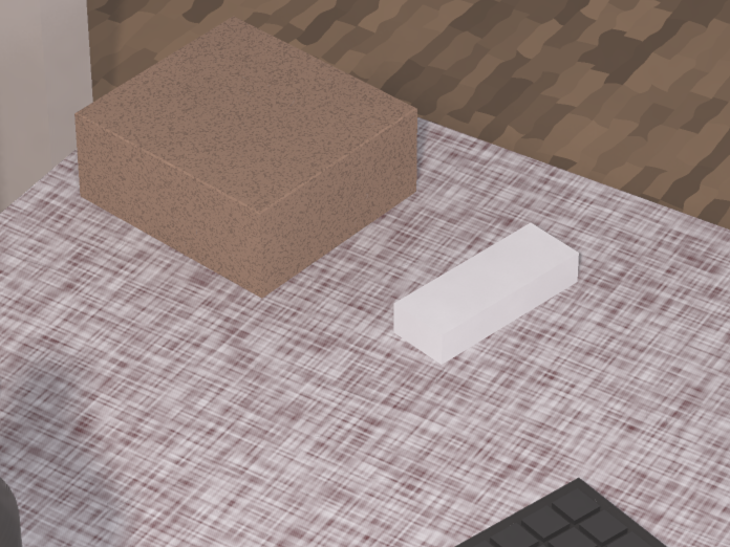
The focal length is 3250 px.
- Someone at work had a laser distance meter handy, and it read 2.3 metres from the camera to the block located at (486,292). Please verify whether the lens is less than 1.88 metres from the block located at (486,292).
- no
